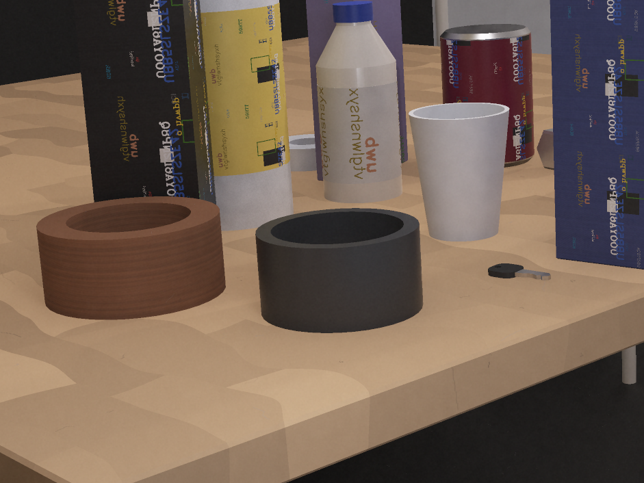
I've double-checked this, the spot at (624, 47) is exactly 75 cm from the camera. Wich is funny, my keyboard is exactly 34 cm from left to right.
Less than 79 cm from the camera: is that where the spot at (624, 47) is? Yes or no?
yes
